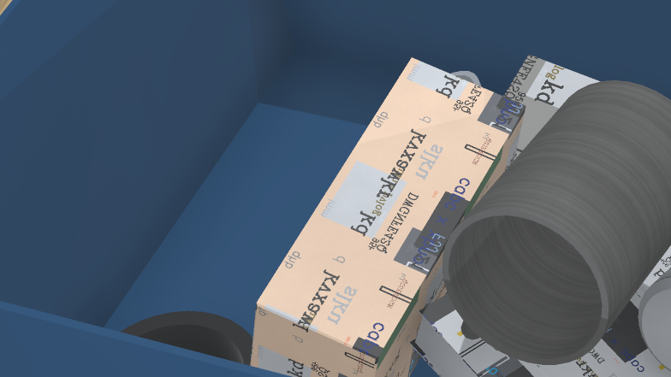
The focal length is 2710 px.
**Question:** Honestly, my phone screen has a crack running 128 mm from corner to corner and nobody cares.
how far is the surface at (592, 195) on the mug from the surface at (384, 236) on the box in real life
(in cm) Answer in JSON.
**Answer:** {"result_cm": 12.7}

